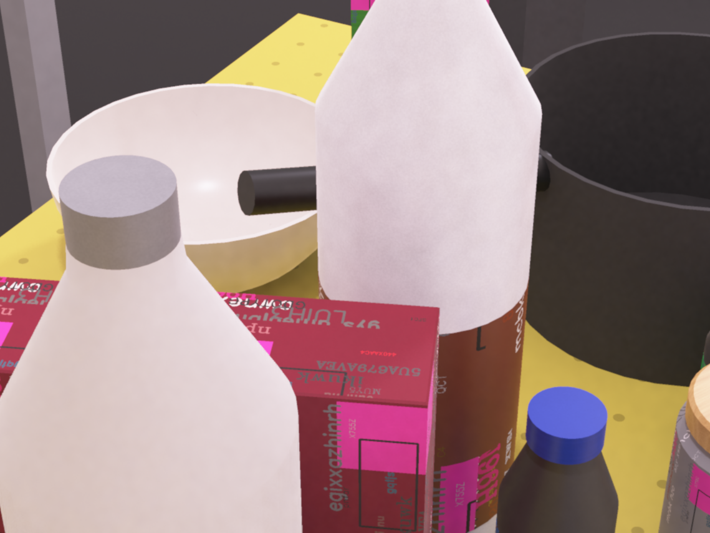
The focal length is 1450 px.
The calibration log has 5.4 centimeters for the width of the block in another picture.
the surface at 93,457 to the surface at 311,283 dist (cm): 49.1
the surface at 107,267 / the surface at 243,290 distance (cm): 46.3
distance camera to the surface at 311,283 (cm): 86.6
